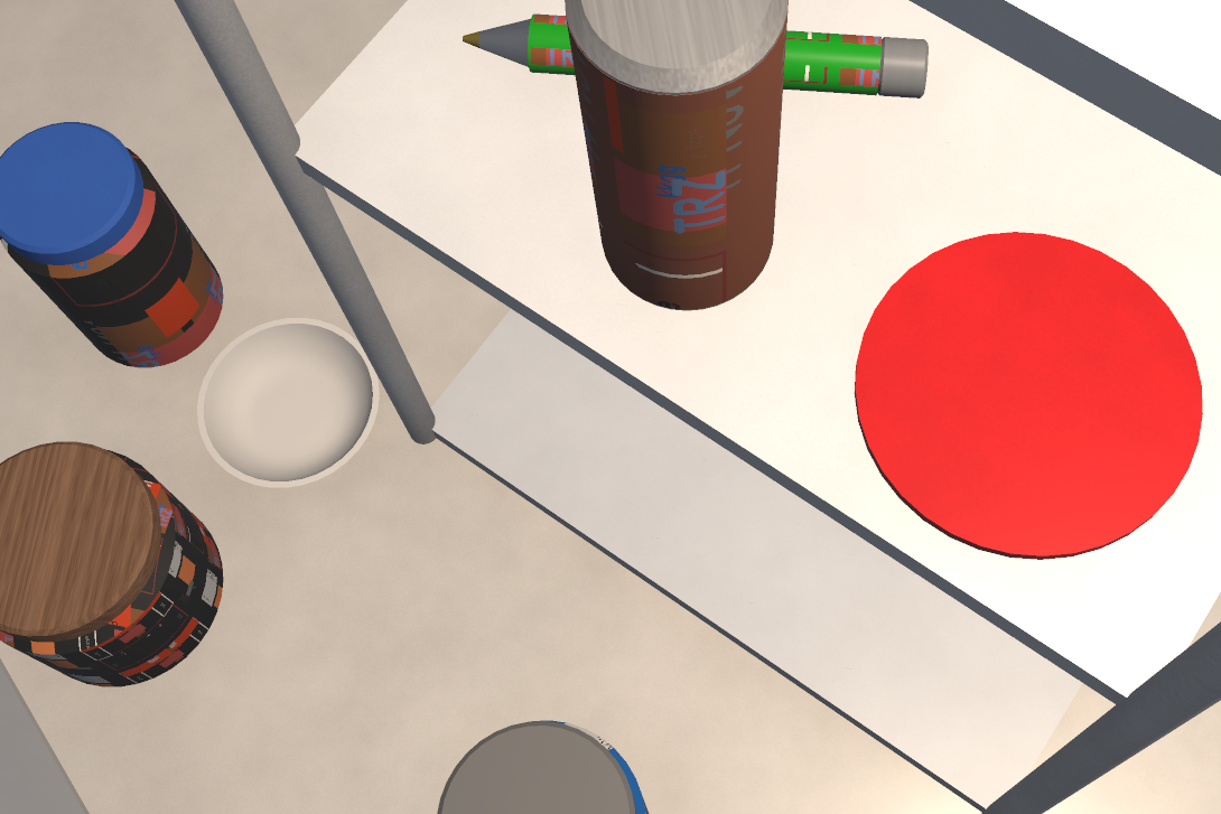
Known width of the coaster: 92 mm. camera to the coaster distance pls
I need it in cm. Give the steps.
Real size = 9.2 cm, as given
Opposite edges: (858, 355), (1199, 436)
Size in the image = √((1199 - 858)² + (436 - 355)²) = 350 px
Focal length ≈ 1630 px
Distance = focal length × real size / size in the image = 1630 × 9.2 / 350 = 42.8 cm
